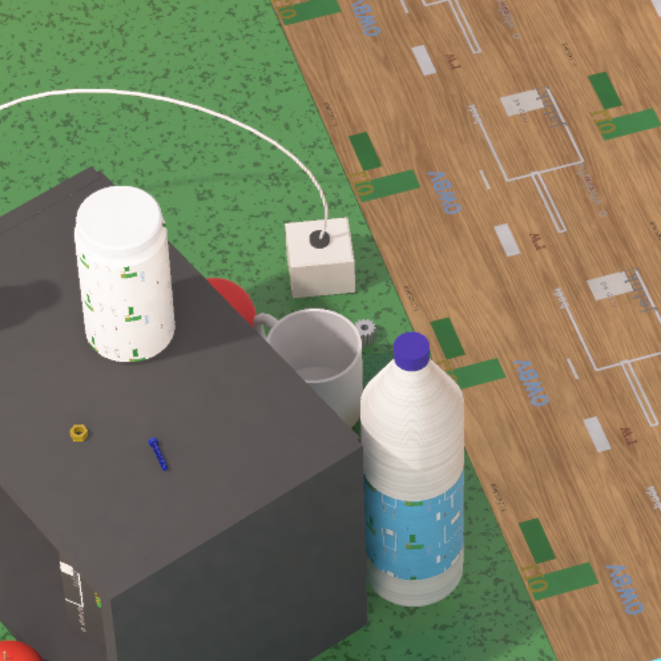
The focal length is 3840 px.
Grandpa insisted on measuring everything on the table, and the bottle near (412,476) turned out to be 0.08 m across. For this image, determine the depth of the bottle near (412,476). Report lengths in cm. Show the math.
Physical span = 8.0 cm, as given
Edge pixels: (363, 468), (463, 468)
Apparent span = 463 − 363 = 100 px
Distance = focal length × physical span ÷ apparent span = 3840 × 8.0 ÷ 100 = 307.2 cm
